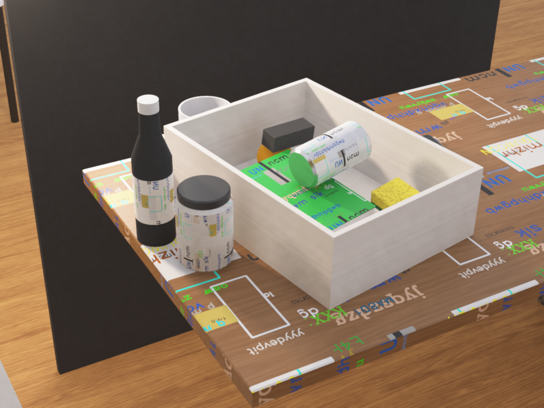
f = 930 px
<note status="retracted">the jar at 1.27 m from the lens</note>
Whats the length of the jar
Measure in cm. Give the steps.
Distance from the camera ≈ 133.7 cm
Endpoints: (203, 175), (205, 272)
Span in pixels = √((205 - 203)² + (272 - 175)²) = 97 px
True span = distance from the camera × span in pixels / focal length = 133.7 × 97 / 930 = 13.9 cm
